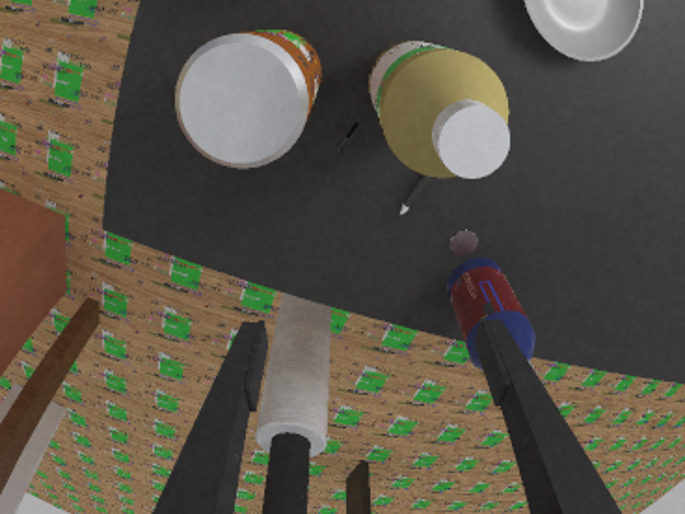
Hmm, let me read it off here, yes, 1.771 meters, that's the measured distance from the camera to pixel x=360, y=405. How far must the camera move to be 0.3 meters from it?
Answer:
Going by the figure you gave, it's 1.471 meters.
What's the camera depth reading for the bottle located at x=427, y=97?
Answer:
It's 0.169 meters away.
